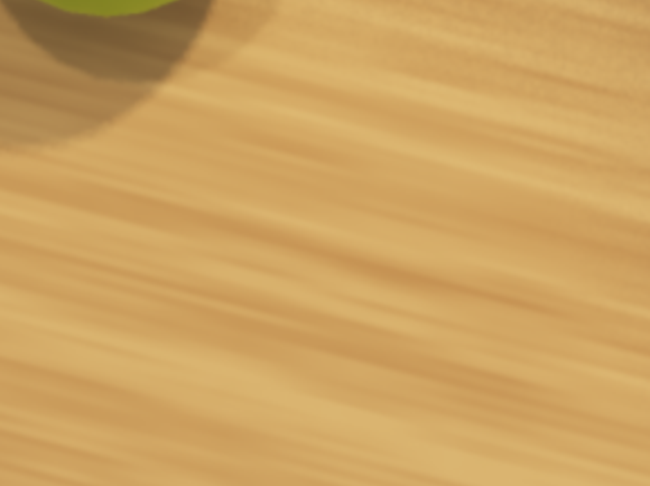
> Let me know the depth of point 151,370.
I'd estimate 1.145 meters.
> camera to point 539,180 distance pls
About 1.154 meters.
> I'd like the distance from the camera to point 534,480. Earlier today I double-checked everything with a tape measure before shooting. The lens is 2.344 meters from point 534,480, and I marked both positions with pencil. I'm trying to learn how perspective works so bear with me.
2.344 meters from the camera.
